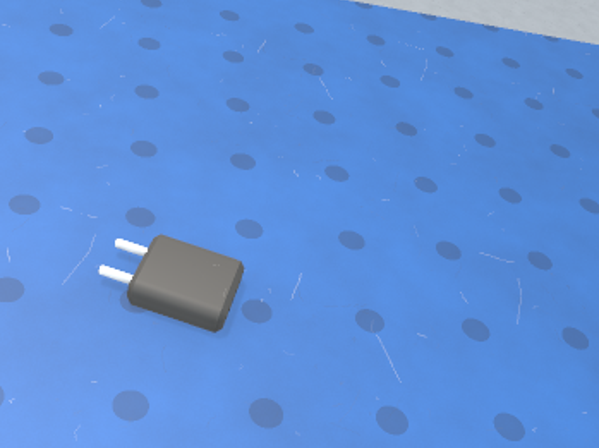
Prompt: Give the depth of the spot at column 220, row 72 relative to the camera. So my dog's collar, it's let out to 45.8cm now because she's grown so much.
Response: Roughly 48.2cm.

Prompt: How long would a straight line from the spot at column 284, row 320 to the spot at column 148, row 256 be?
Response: Roughly 6.9cm.

